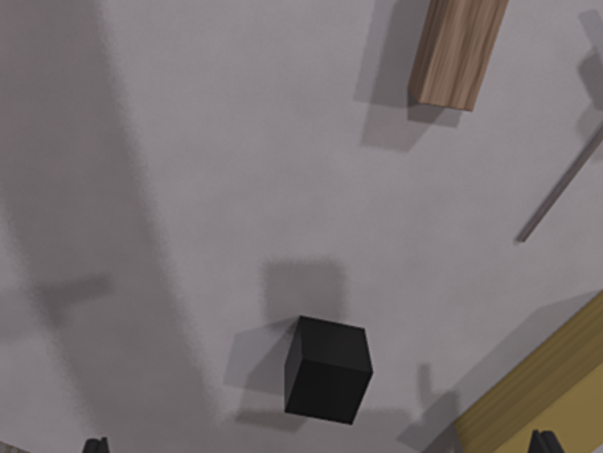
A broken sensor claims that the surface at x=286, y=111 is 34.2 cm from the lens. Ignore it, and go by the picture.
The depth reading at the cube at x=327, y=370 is 26.9 cm.
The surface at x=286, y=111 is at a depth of 24.8 cm.
